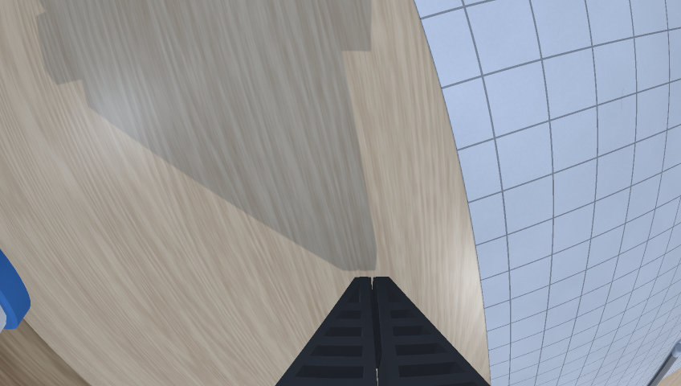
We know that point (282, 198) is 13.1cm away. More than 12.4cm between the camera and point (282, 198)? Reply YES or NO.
YES
